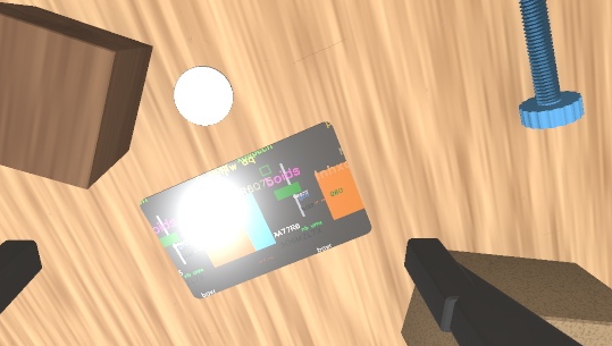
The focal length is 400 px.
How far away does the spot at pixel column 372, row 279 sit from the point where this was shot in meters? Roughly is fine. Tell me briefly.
0.19 metres from the camera.

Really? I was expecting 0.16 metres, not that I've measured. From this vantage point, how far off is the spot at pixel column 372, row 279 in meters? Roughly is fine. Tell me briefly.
Close to 0.19 metres.

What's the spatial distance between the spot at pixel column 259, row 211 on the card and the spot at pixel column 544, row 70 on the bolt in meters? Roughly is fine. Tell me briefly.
It's about 0.12 metres.

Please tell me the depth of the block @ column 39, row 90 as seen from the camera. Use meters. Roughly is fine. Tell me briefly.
Maybe 0.1 metres.

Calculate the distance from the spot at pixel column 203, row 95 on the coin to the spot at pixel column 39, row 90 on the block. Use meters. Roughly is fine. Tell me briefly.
That's roughly 0.06 metres.

